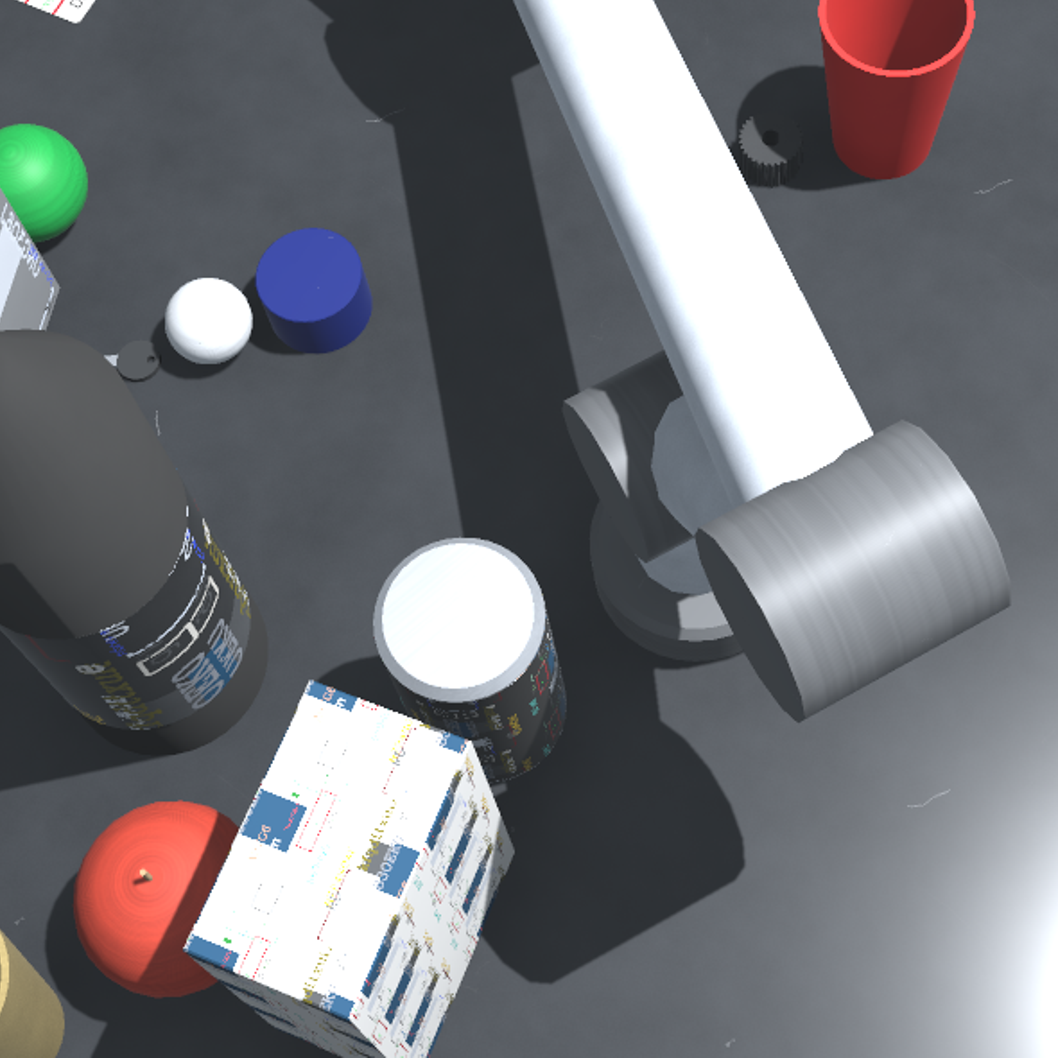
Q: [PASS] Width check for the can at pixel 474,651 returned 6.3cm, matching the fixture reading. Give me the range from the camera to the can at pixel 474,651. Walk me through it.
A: True size = 6.3 cm (your figure)
Edges: (391, 681), (553, 640)
Apparent size = √((553 - 391)² + (681 - 640)²) = 167 px
Focal length ≈ 2140 px
Depth = focal length · true size / apparent size = 2140 · 6.3 / 167 = 80.7 cm
